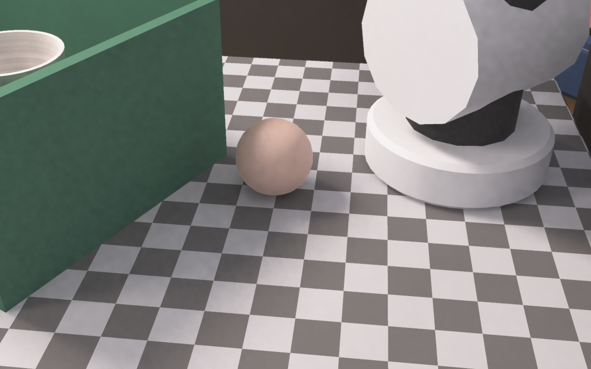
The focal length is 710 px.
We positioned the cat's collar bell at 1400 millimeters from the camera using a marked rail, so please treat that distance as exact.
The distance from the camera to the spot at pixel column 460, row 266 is 427 millimeters.
